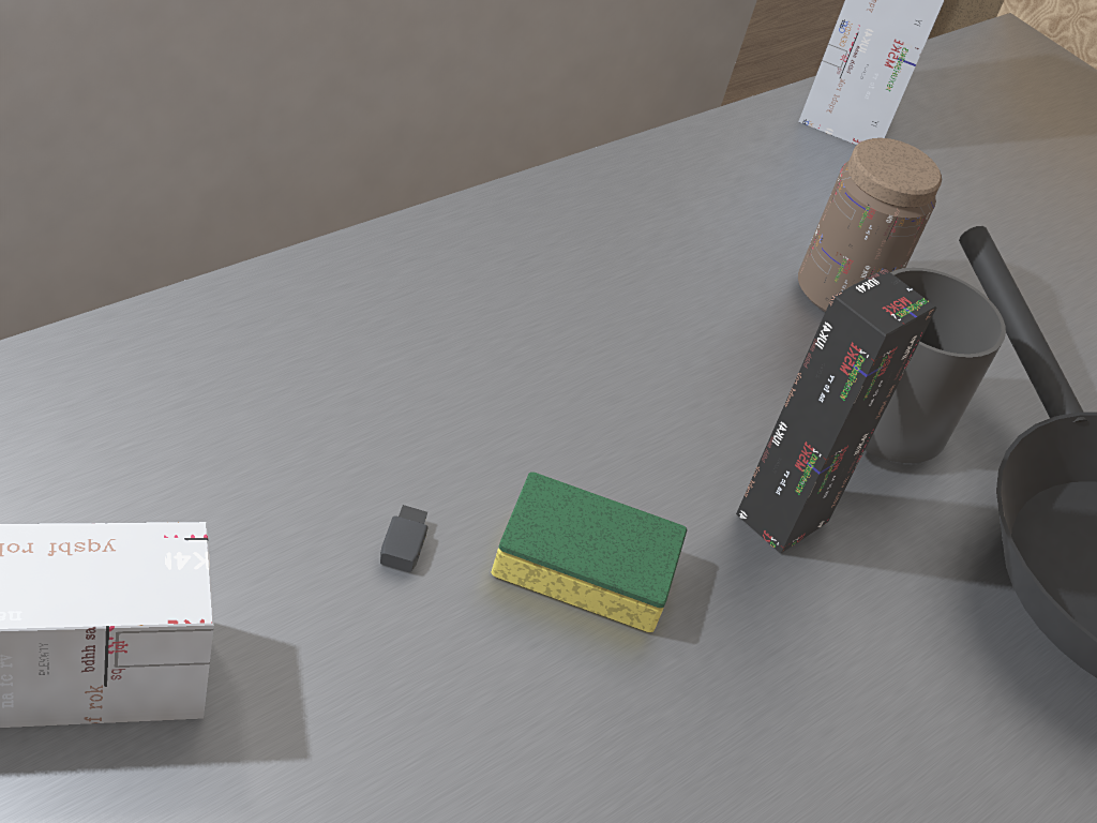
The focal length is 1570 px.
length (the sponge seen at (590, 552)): 99 mm
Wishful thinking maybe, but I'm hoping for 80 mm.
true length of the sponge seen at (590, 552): 99 mm
